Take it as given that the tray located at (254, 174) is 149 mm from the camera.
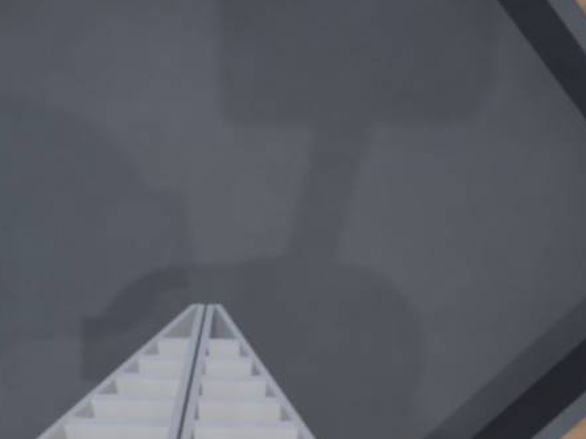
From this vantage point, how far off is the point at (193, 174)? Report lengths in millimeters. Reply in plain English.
That's 147 mm.

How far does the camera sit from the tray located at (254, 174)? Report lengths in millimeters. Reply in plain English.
It's 149 mm, as stated.

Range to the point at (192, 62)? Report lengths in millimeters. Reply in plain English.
That's 144 mm.

